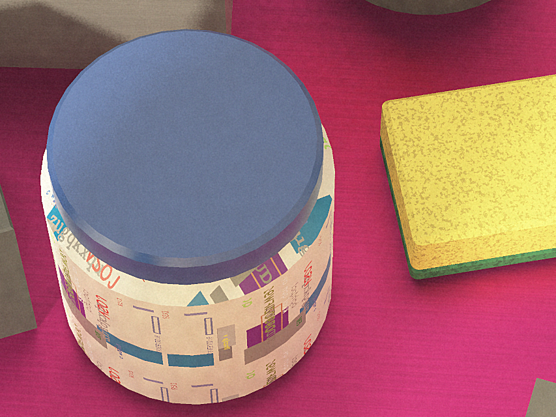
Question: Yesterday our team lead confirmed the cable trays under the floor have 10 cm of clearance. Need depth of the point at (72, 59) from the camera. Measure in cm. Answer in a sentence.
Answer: The range from the camera to the point at (72, 59) is 77 cm.

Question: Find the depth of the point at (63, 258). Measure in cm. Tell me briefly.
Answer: The scene depth at the point at (63, 258) is 67 cm.

